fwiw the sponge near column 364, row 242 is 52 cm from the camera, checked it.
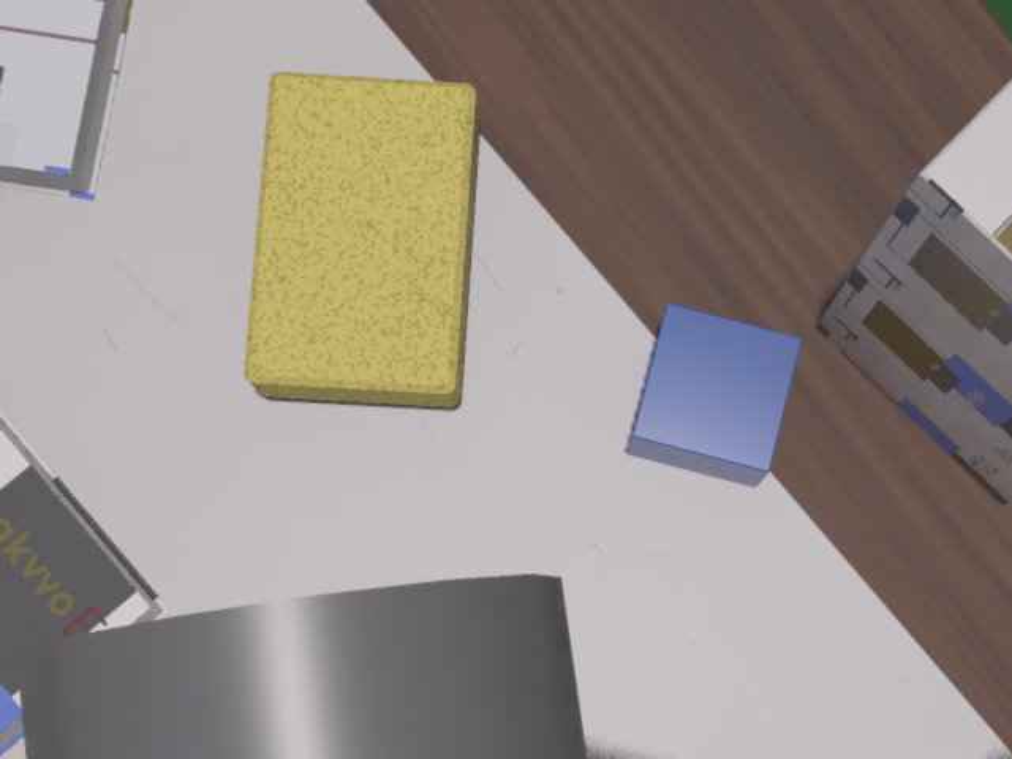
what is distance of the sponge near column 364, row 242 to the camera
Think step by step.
Distance from the camera ≈ 52.0 cm, as given
No estimate is needed, so the answer is 52.0 cm.
